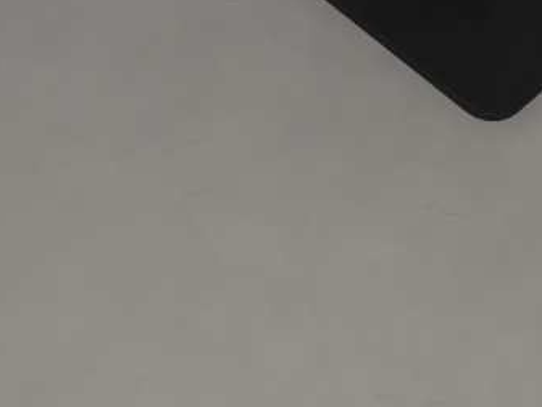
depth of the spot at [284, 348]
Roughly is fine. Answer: approximately 0.61m
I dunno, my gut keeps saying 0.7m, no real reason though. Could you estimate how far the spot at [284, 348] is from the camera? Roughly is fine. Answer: approximately 0.61m
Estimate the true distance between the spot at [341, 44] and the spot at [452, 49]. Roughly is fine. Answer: approximately 0.08m
